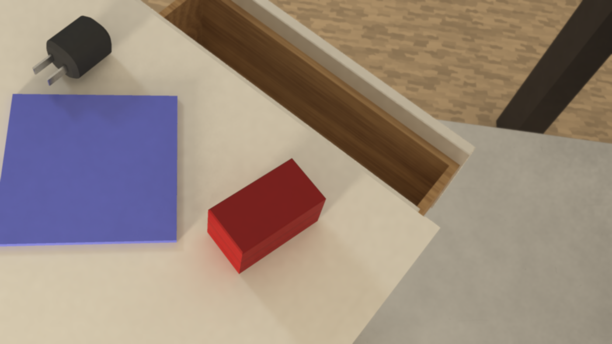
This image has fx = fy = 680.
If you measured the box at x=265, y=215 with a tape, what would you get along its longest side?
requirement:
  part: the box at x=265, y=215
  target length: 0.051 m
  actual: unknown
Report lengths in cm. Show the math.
Depth ≈ 40.3 cm
Endpoints: (217, 245), (311, 182)
Apparent size = sqrt((311 - 217)^2 + (245 - 182)^2) = 113 px
Physical size = depth * apparent size / focal length = 40.3 * 113 / 680 = 6.7 cm
